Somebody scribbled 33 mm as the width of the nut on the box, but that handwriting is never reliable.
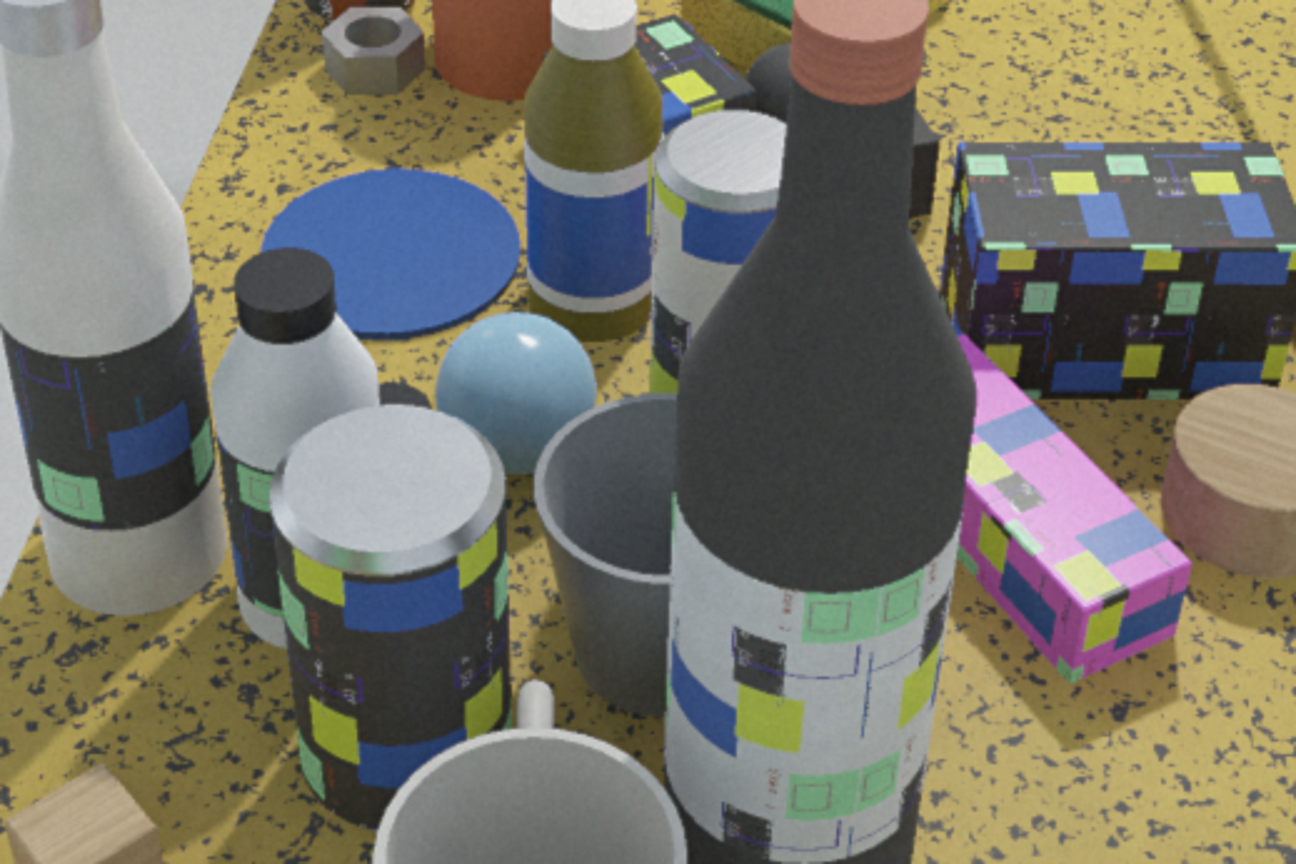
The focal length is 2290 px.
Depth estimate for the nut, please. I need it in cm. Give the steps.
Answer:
True size ≈ 4.3 cm
Edges: (323, 51), (423, 51)
Size in pixels = 423 - 323 = 100 px
Distance from the camera = focal length × true size / size in pixels = 2290 × 4.3 / 100 = 98.5 cm
